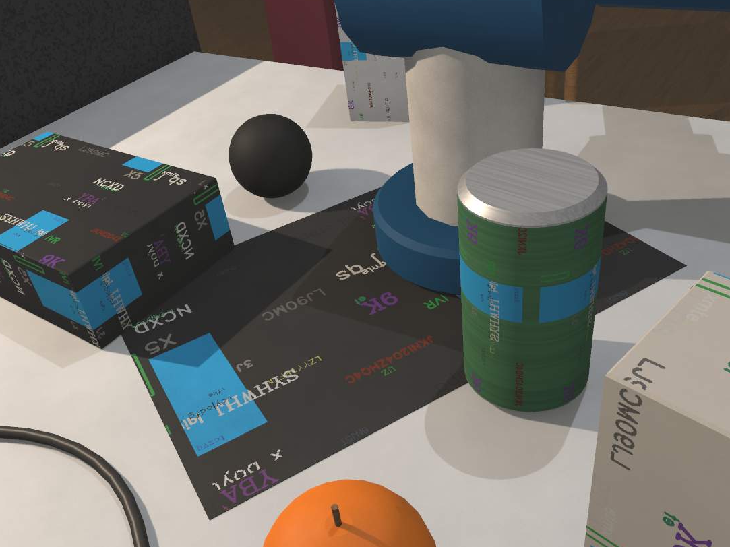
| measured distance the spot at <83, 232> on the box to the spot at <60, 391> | 100 millimeters |
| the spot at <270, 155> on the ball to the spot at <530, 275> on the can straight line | 280 millimeters |
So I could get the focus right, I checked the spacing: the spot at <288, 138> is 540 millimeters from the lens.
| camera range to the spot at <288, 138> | 540 millimeters |
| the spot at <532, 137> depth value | 426 millimeters |
